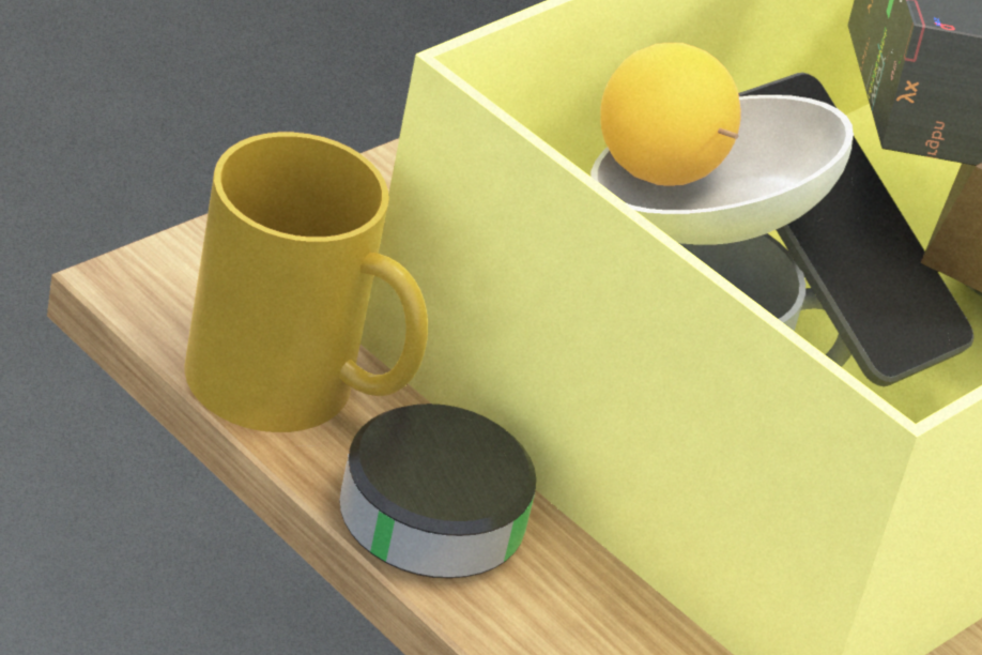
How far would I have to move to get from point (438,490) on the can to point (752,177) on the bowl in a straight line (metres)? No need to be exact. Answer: 0.2 m
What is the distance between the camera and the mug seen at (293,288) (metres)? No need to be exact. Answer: 1.5 m
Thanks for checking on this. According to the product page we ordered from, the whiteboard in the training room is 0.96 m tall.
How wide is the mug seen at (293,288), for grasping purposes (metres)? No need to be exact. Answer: 0.1 m
